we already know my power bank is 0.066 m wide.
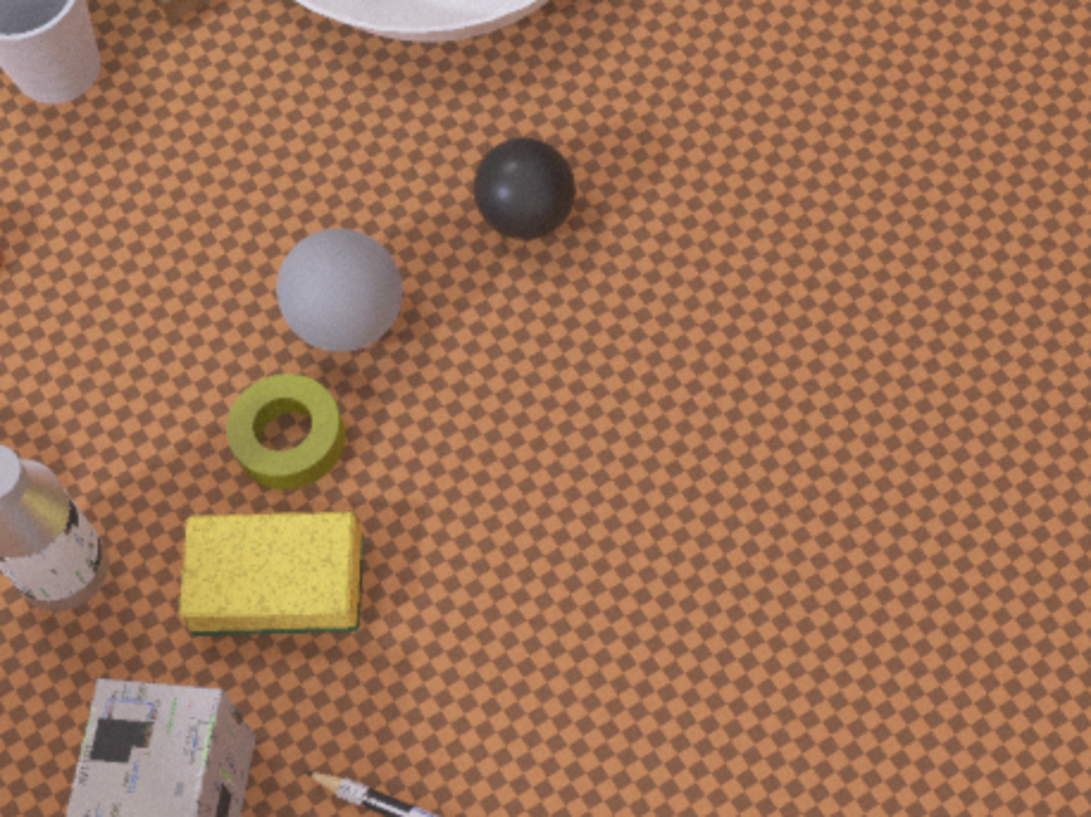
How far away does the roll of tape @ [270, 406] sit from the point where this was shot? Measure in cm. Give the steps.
Real size ≈ 5.8 cm
Opposite edges: (237, 456), (335, 407)
Size in the image = sqrt((335 - 237)^2 + (456 - 407)^2) = 110 px
Focal length ≈ 2530 px
Depth = focal length * real size / size in the image = 2530 * 5.8 / 110 = 133.4 cm
